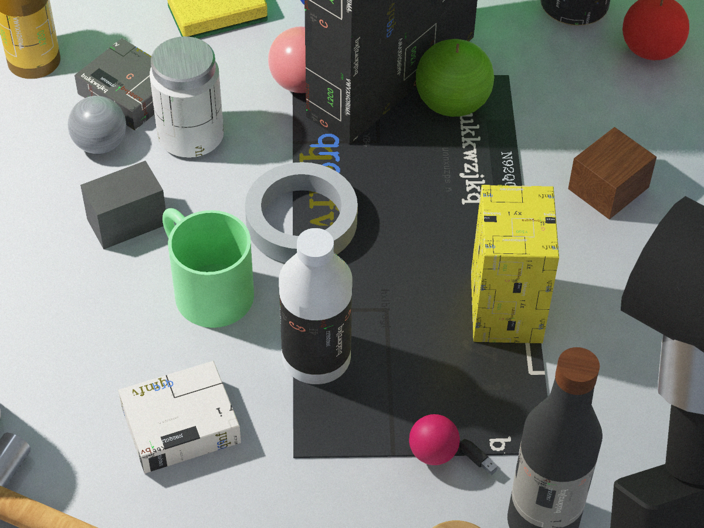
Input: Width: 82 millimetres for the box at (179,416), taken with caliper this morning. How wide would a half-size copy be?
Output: 41 millimetres
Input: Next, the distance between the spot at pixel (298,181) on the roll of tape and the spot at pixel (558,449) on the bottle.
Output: 424 millimetres
